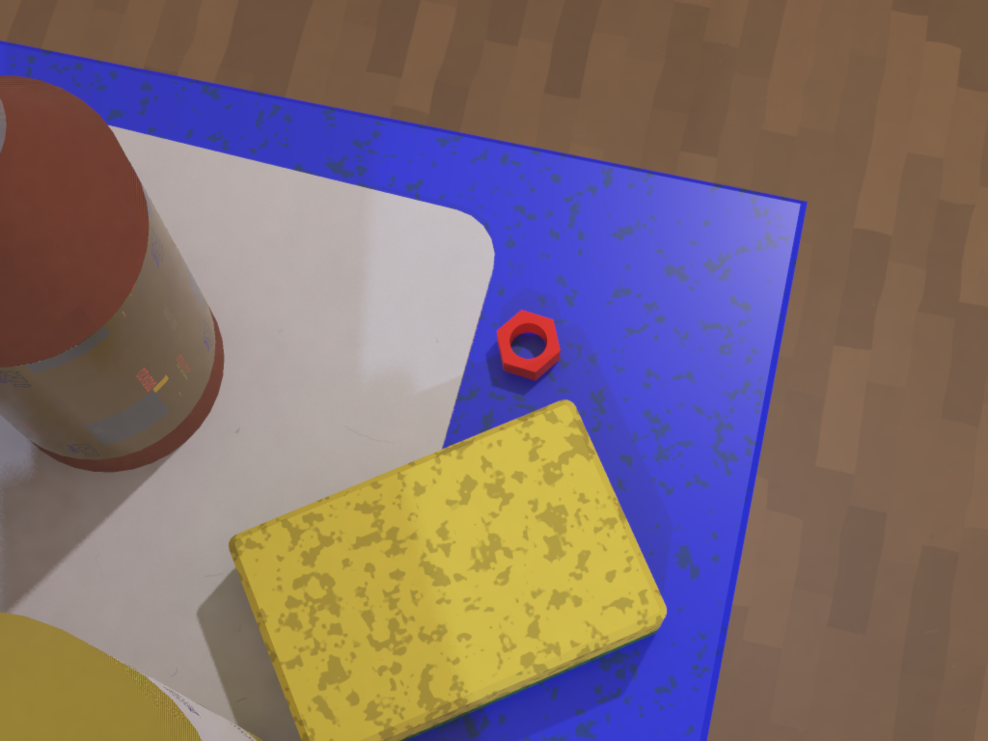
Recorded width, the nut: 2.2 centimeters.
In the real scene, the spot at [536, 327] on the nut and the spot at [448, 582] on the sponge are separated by 11.2 centimeters, point to point.
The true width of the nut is 2.2 centimeters.
